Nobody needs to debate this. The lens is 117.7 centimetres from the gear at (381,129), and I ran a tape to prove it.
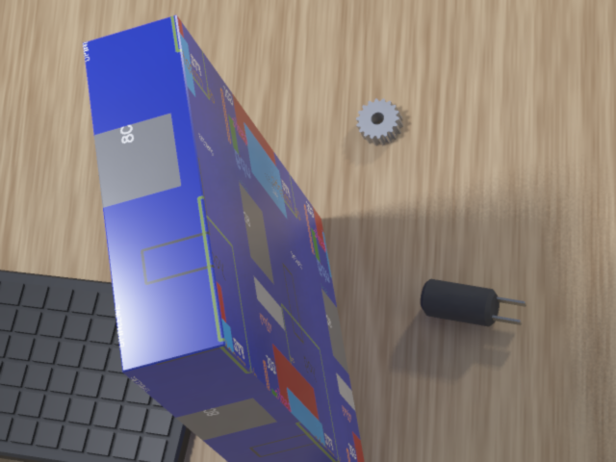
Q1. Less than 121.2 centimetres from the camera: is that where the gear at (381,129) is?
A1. yep

